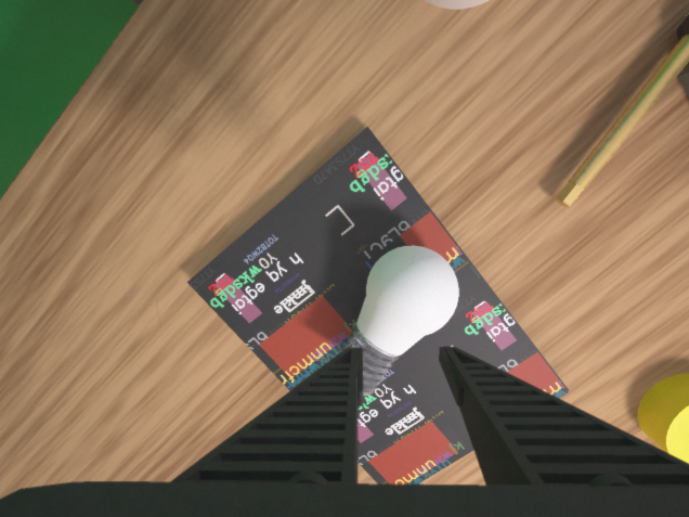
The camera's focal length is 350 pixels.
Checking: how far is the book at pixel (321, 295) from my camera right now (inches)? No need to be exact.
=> Roughly 7 inches.
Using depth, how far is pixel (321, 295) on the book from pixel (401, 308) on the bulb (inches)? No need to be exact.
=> Roughly 2 inches.
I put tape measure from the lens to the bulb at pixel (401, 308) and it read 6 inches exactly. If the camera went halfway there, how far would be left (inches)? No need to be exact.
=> 3 inches.
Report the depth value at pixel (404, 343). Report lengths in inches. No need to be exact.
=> Roughly 6 inches.
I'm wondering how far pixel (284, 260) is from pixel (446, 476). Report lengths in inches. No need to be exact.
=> Roughly 7 inches.
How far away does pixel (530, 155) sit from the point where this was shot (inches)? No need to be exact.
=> Roughly 7 inches.
